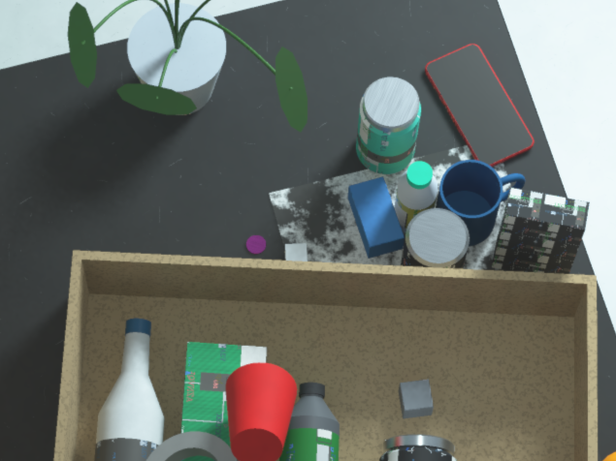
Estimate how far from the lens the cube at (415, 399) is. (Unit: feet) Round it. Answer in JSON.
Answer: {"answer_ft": 8}
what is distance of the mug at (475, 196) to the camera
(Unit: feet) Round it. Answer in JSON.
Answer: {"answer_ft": 9}
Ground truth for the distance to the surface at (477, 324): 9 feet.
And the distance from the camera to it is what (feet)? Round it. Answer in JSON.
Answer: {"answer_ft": 9}
